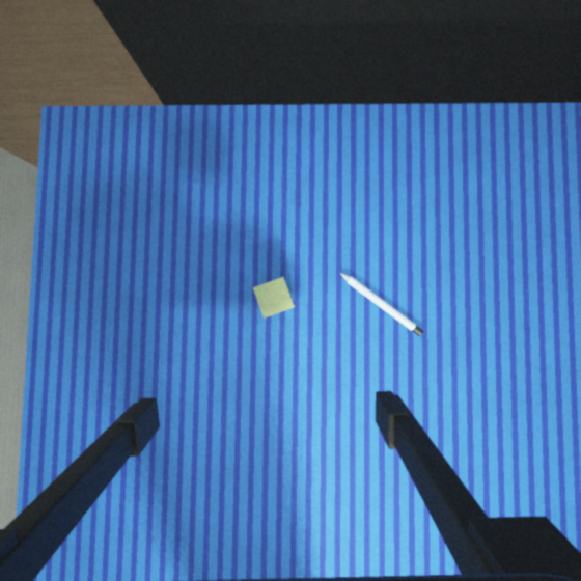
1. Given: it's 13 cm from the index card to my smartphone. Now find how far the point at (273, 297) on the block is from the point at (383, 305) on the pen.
13.5 cm
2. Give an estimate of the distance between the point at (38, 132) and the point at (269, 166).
135.3 cm
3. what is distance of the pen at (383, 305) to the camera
33.3 cm
